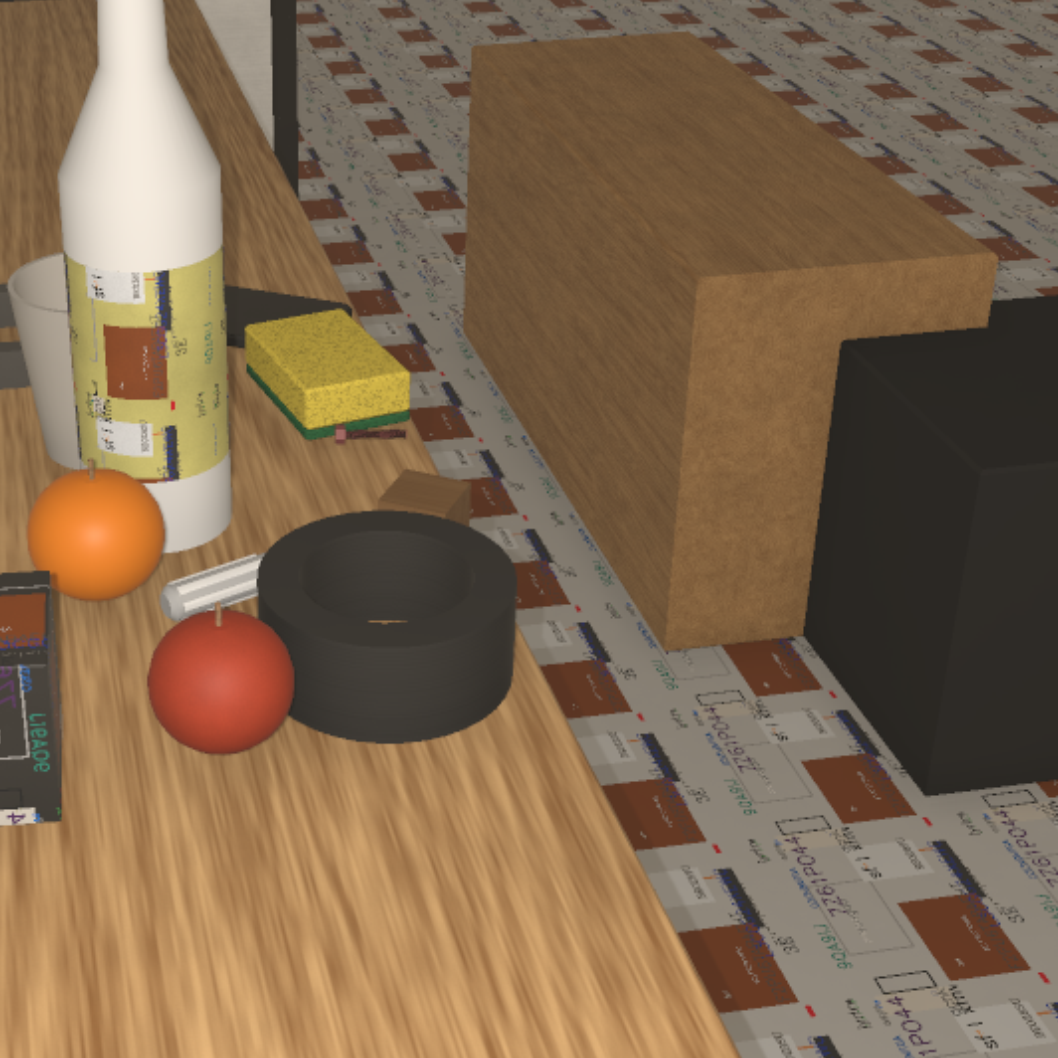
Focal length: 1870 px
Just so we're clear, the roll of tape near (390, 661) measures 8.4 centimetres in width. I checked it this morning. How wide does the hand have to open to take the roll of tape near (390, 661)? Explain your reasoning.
True size ≈ 8.4 cm, as given
So the width is 8.4 cm.
